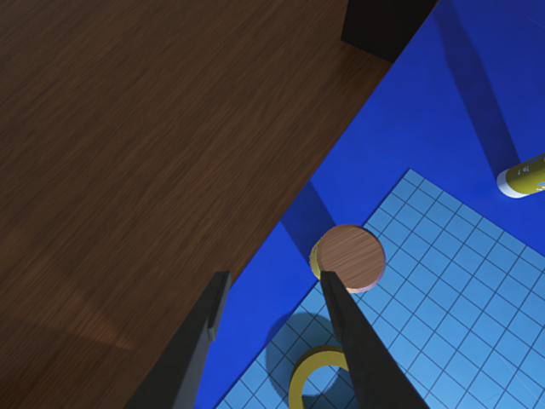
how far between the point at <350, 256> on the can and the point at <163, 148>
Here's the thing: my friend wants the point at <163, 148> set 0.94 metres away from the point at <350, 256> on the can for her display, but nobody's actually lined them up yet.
1.408 metres
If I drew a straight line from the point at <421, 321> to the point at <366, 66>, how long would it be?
1.52 metres
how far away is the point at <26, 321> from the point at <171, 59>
1.722 metres
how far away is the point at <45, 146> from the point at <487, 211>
2.114 metres
